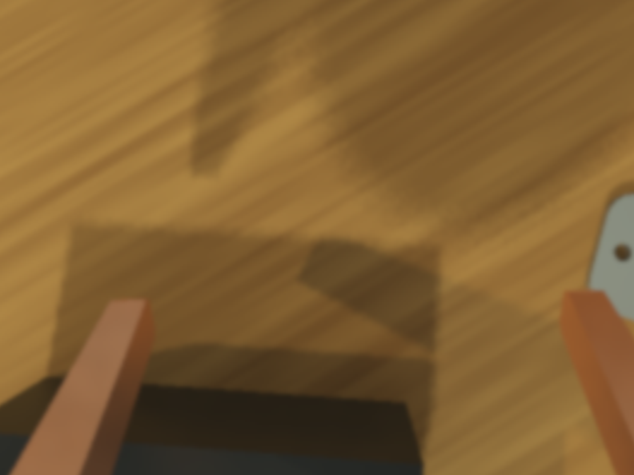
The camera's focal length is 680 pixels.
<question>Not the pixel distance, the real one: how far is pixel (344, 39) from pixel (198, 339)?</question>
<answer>The direct distance between pixel (344, 39) and pixel (198, 339) works out to 7.7 cm.</answer>
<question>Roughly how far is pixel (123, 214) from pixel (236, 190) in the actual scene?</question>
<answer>Pixel (123, 214) and pixel (236, 190) are 2.7 cm apart.</answer>
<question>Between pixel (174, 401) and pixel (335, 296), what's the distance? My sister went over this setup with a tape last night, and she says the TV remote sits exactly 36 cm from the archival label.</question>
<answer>The straight-line distance between pixel (174, 401) and pixel (335, 296) is 4.1 cm.</answer>
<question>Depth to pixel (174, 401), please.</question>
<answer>In camera coordinates, pixel (174, 401) has a depth of 15.1 cm.</answer>
